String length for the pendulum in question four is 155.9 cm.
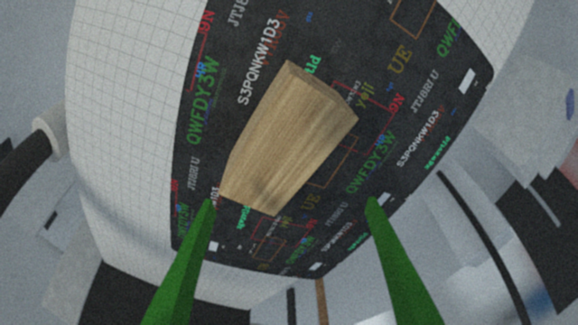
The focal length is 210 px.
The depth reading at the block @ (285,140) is 15.8 cm.
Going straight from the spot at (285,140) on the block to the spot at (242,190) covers 6.4 cm.
